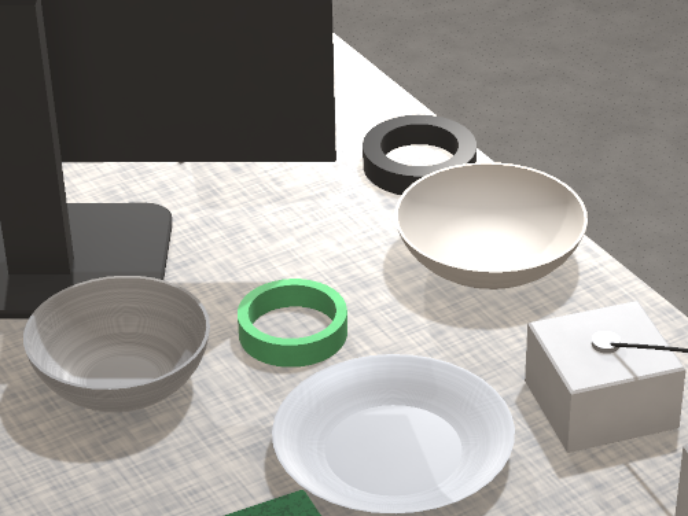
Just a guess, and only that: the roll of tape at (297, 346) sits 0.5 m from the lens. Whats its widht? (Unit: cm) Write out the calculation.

Depth ≈ 166.7 cm
Edges: (238, 323), (346, 323)
Span in the image = 346 - 238 = 108 px
Focal length ≈ 1950 px
True span = depth * span in the image / focal length = 166.7 * 108 / 1950 = 9.2 cm
